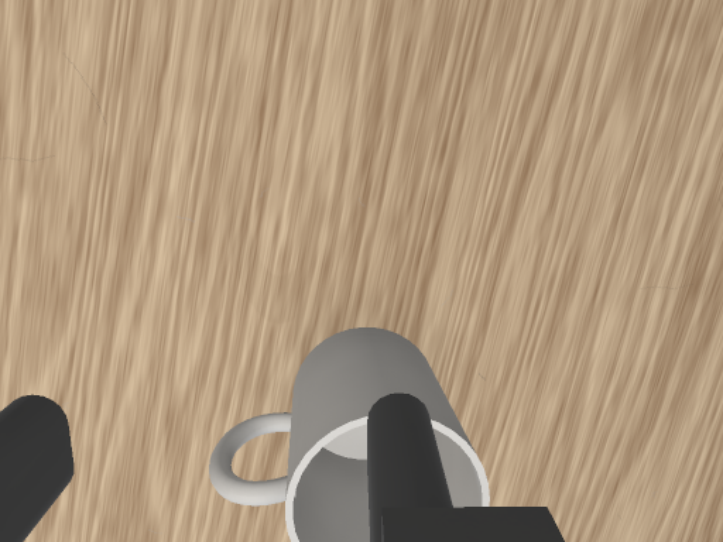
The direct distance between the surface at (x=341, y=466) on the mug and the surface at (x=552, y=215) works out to 0.181 m.
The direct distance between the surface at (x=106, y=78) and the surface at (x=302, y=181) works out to 0.107 m.
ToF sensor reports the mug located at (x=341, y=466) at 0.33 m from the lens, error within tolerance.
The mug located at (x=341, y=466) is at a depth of 0.33 m.
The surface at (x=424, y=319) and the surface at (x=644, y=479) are 0.176 m apart.
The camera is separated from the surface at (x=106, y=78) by 0.292 m.
